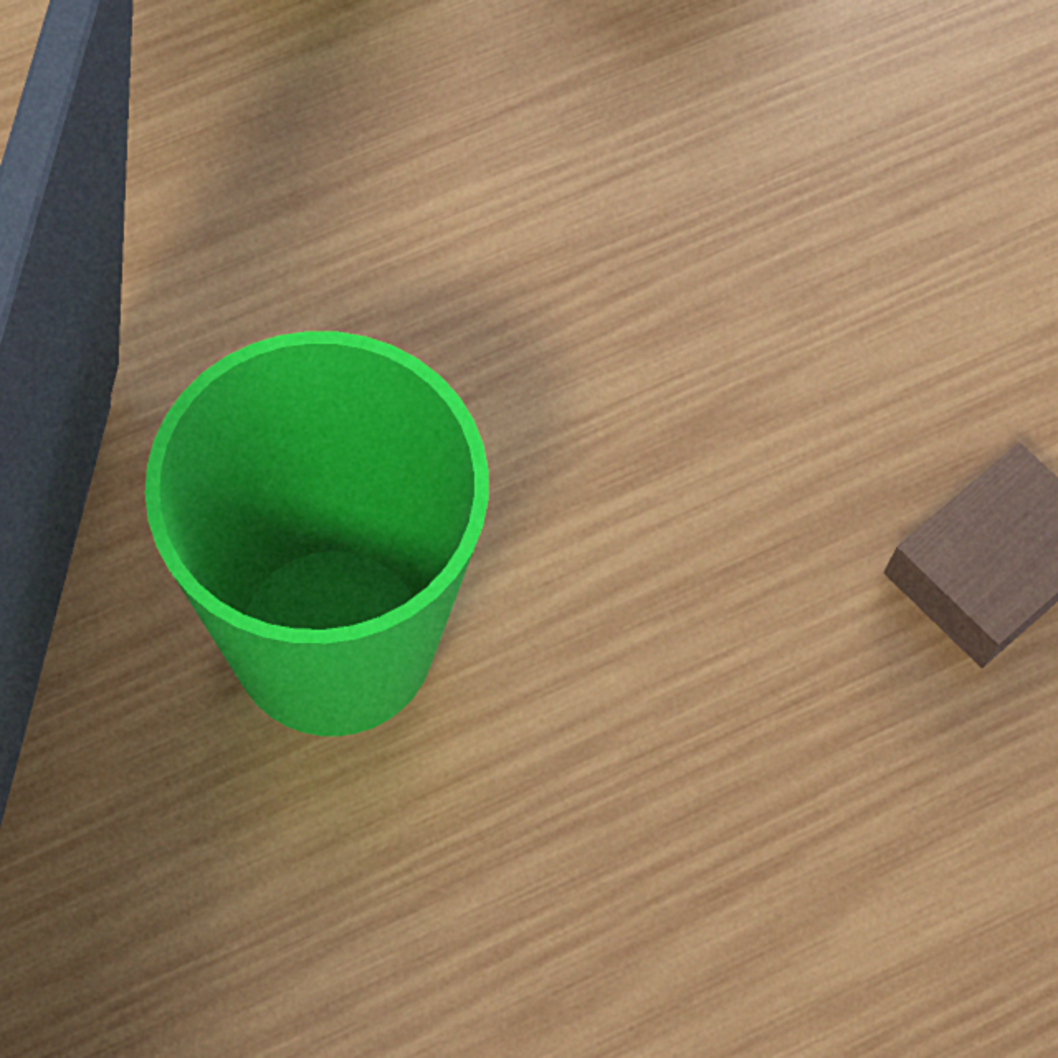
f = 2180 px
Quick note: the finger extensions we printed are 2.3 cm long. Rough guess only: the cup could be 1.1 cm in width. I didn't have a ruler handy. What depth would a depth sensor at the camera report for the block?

52.6 cm

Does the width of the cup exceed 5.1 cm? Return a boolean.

True

